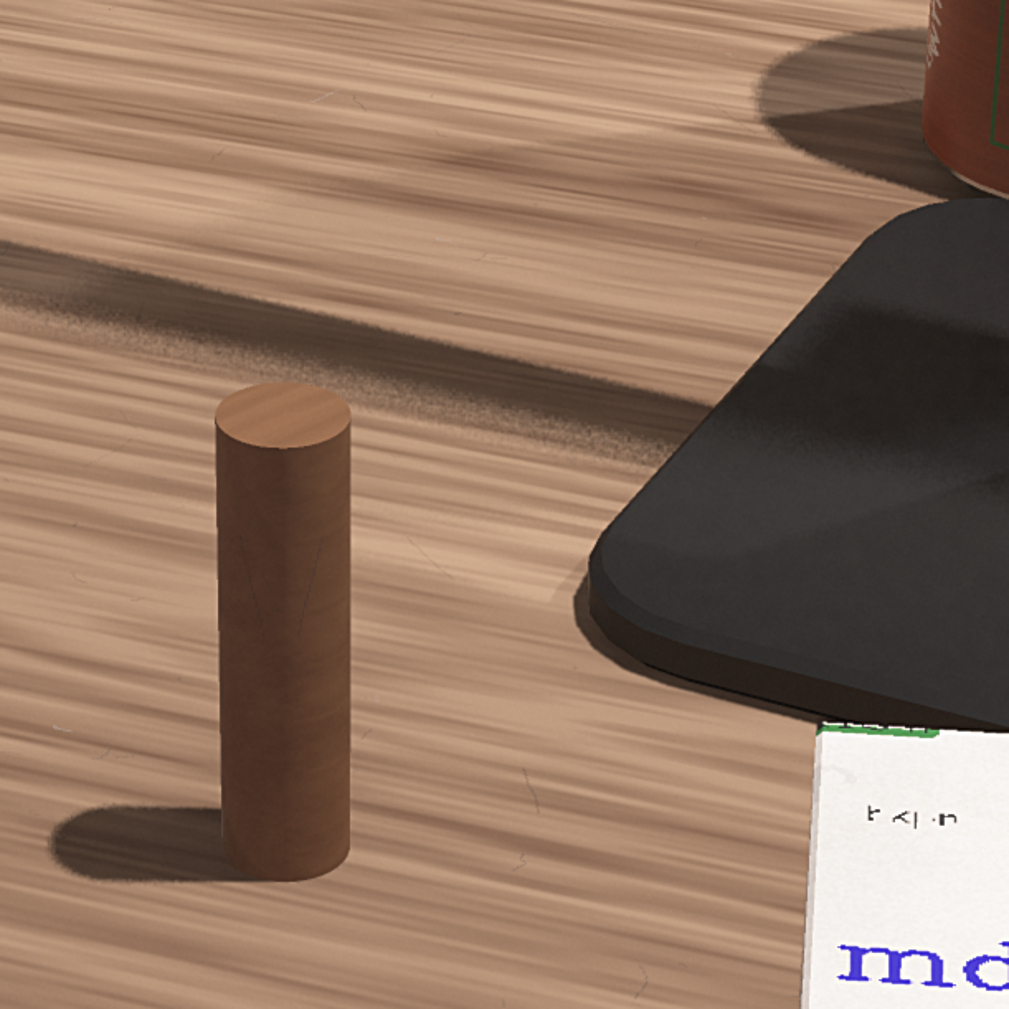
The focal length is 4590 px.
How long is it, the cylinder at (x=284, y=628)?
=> Approximately 7.6 centimetres
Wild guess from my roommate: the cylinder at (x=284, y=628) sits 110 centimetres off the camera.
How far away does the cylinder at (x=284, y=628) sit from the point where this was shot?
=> Approximately 65.4 centimetres
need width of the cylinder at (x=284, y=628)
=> Approximately 1.9 centimetres
